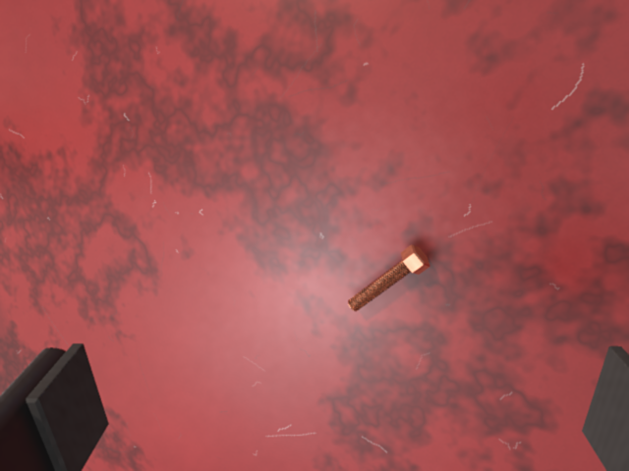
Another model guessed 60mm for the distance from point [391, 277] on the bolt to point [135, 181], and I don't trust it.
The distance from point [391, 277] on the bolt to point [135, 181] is 112mm.
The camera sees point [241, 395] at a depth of 181mm.
